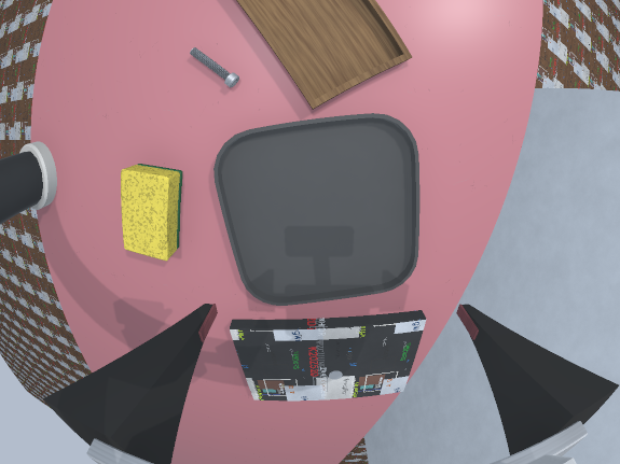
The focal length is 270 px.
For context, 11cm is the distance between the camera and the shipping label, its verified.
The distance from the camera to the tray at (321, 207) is 24.8cm.
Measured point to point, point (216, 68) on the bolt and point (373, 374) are 40.1cm apart.
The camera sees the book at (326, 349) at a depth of 30.3cm.
